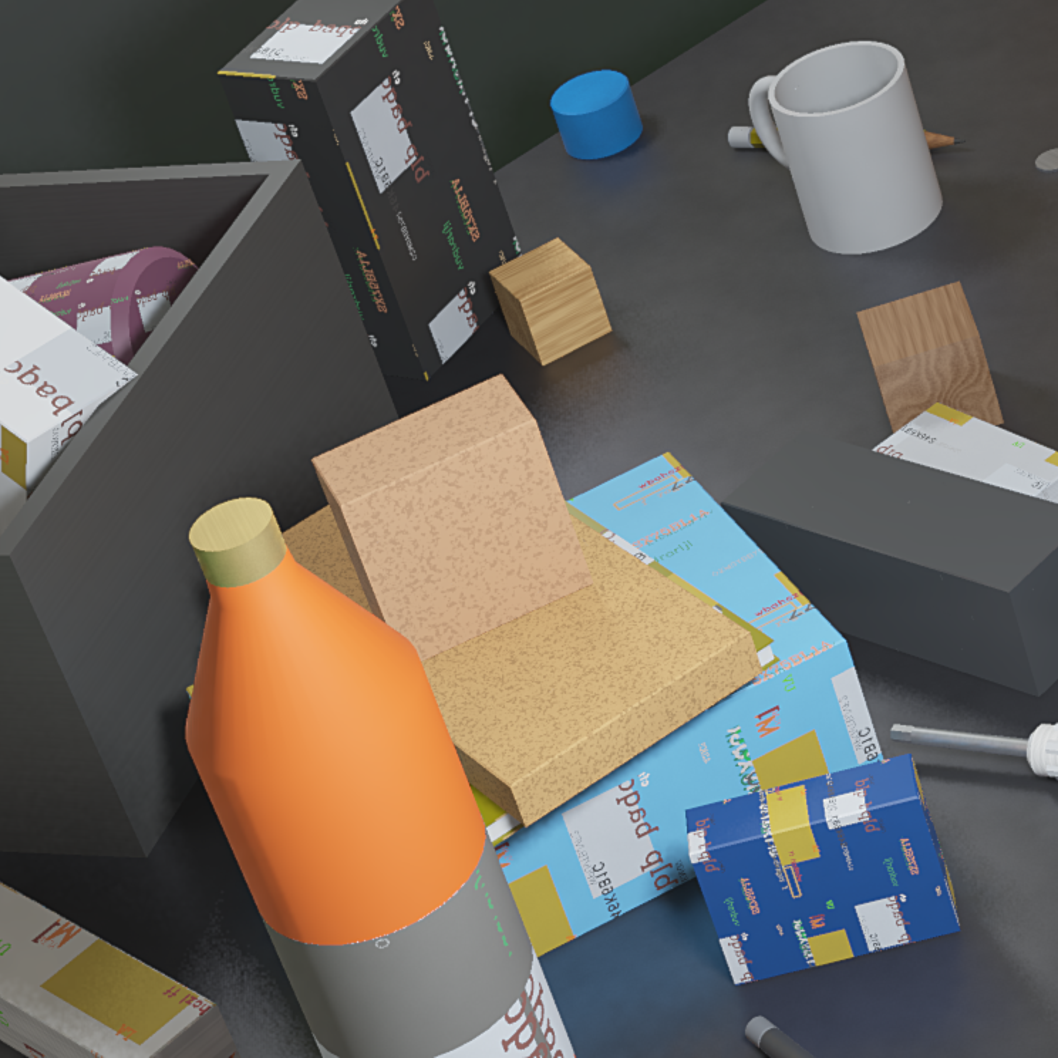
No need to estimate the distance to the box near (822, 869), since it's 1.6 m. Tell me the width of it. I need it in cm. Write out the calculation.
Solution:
Distance = 160.0 cm (given)
Edge pixels: (706, 899), (938, 841)
Size in the image = √((938 − 706)² + (899 − 841)²) = 239 px
Focal length ≈ 4080 px
Real size = distance × size in the image / focal length = 160.0 × 239 / 4080 = 9.4 cm
